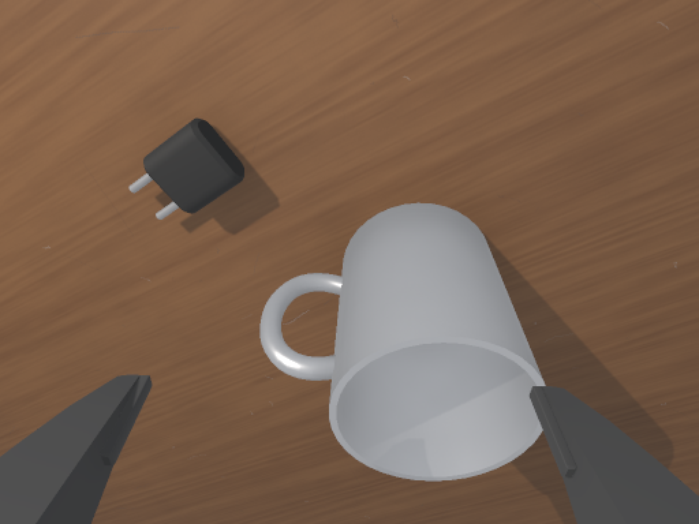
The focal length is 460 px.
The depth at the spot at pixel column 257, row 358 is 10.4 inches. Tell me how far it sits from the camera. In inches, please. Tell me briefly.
10.4 inches.
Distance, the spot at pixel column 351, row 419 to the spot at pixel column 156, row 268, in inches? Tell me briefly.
5 inches
